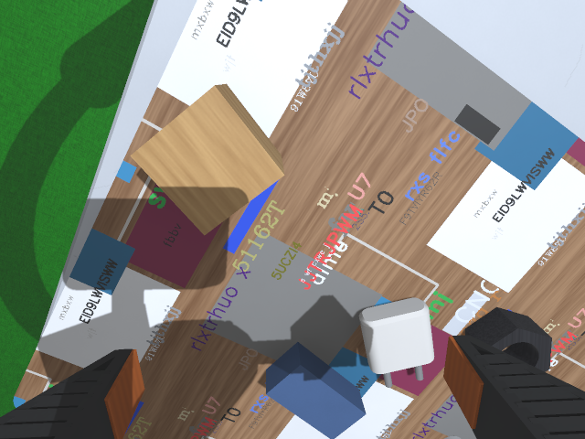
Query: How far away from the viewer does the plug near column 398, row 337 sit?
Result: 8 inches.
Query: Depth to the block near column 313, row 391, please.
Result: 8.3 inches.
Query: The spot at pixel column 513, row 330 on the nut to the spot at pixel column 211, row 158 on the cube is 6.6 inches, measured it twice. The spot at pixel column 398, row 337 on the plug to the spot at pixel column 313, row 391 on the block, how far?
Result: 2 inches.
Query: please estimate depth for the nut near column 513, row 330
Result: 7.3 inches.
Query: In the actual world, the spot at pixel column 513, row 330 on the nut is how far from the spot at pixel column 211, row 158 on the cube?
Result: 6.6 inches.
